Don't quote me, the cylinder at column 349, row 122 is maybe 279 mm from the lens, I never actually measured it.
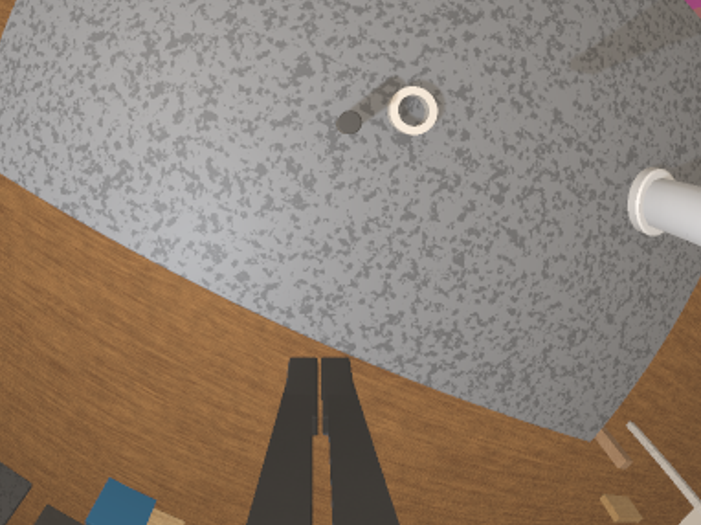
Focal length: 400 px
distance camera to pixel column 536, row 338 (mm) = 489
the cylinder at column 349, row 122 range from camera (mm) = 316
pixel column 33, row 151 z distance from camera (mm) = 374
